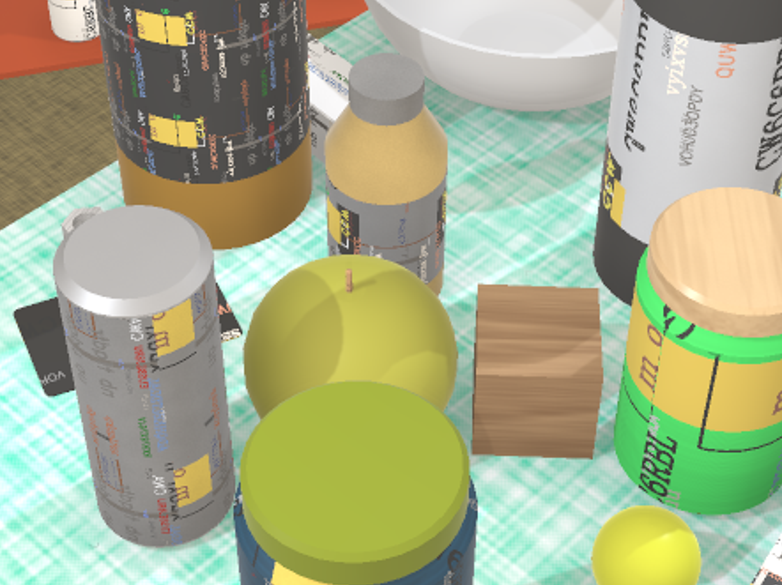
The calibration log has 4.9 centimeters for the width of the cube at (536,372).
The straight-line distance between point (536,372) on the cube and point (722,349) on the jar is 8.5 centimeters.
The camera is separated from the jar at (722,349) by 59 centimeters.
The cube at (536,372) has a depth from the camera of 64.6 centimeters.
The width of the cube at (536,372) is 4.9 centimeters.
